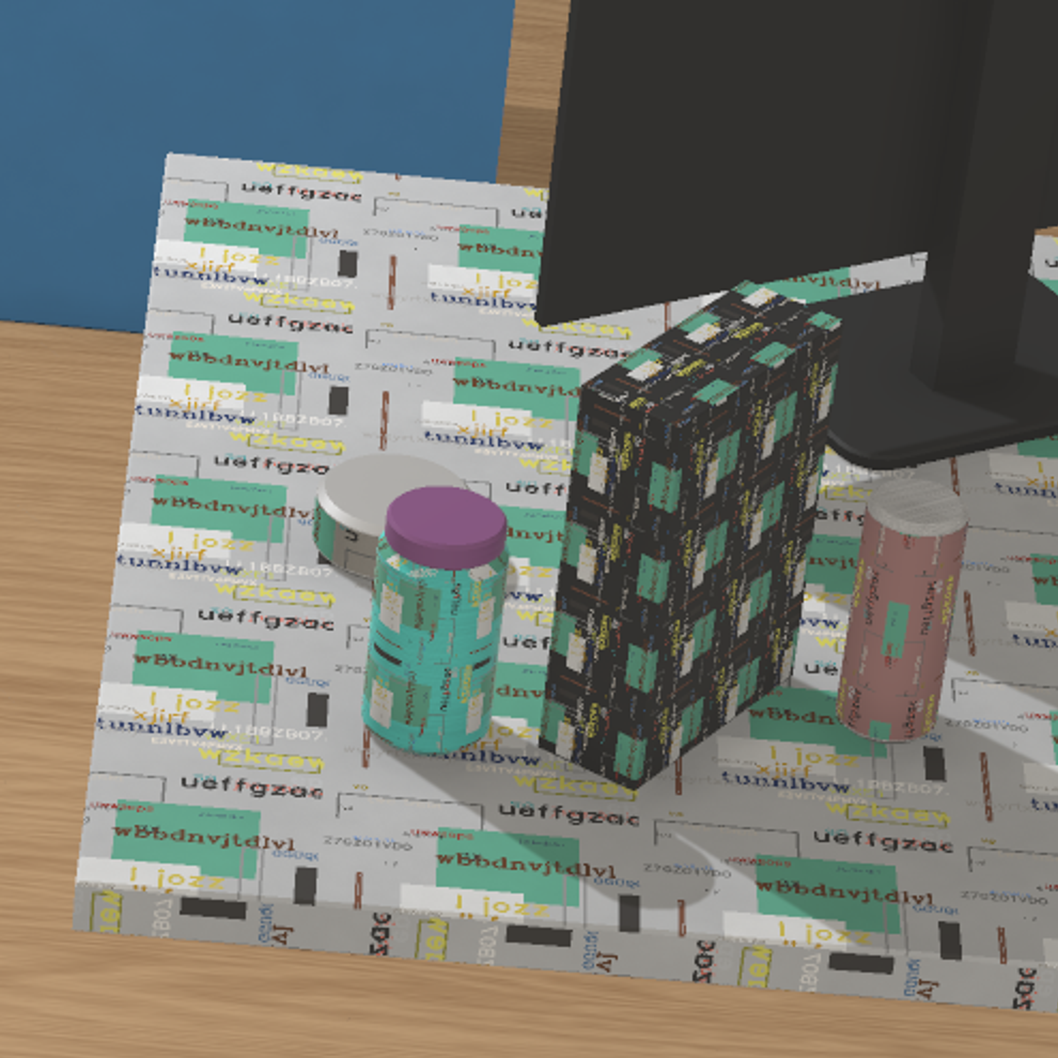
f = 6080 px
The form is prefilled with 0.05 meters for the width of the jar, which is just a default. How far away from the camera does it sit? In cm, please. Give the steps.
True size ≈ 6.4 cm
Edge pixels: (373, 614), (500, 627)
Size in the image = √((500 - 373)² + (627 - 614)²) = 128 px
Distance = focal length × true size / size in the image = 6080 × 6.4 / 128 = 304.0 cm
